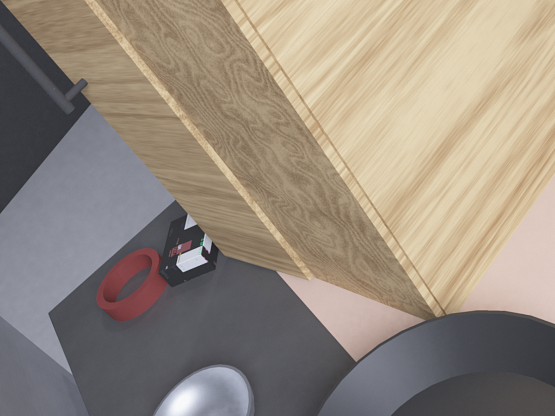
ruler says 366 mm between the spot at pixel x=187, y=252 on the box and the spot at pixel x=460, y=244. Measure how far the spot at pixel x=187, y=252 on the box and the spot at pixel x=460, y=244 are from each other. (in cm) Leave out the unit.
36.6
